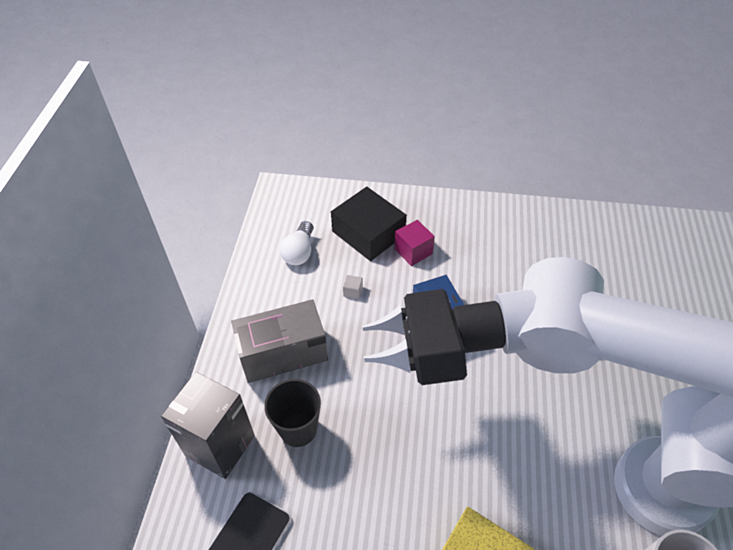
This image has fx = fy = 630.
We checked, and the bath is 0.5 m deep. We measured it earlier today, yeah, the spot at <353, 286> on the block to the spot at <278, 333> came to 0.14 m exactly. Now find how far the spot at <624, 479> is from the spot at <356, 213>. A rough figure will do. 0.48 m
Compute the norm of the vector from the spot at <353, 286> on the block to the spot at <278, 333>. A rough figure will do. 0.14 m
